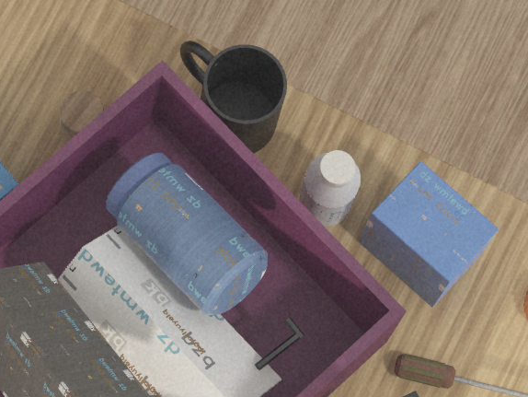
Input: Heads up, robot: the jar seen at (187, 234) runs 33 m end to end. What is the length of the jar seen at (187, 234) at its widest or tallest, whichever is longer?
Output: It looks closer to 0.15 m, so I'd double-check that 33 m.
